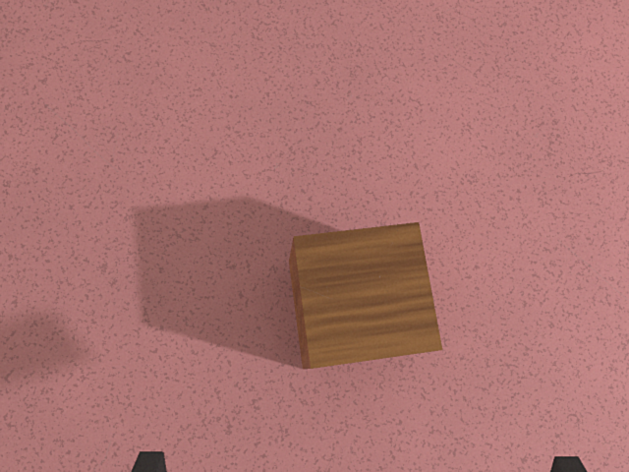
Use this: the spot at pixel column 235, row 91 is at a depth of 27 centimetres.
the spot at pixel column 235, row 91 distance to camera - 27 centimetres
